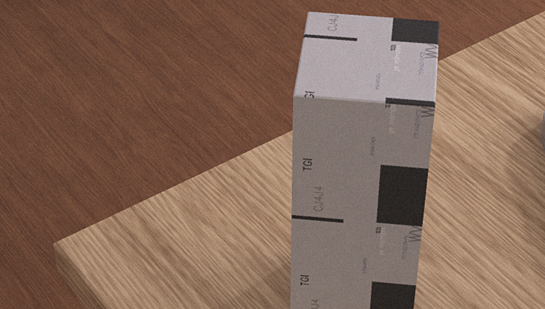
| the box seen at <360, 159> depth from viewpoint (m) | 0.695 |
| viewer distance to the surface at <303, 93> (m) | 0.672 |
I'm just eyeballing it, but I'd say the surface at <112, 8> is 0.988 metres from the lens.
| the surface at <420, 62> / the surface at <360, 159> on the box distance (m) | 0.059 |
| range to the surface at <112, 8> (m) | 2.151 |
